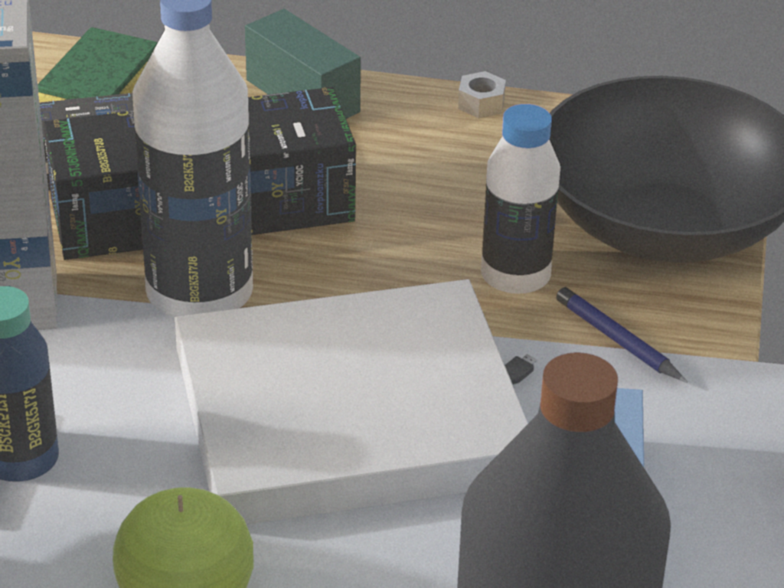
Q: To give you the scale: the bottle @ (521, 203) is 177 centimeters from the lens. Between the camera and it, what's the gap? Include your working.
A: Depth ≈ 177.0 cm, as given
So the depth is 177.0 cm.
